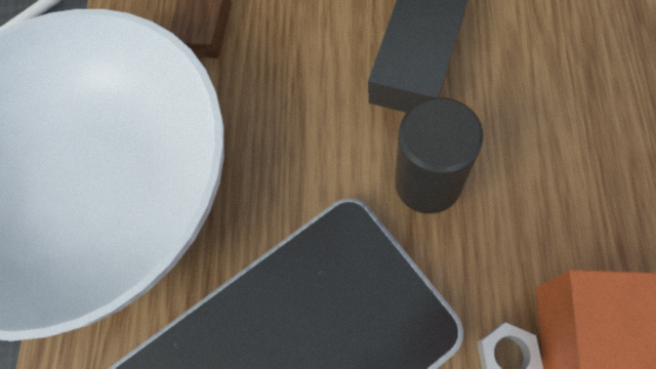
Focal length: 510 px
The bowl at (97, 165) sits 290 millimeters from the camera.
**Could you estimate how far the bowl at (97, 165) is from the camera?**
290 millimeters

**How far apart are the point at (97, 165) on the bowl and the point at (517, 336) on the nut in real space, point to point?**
238 millimeters

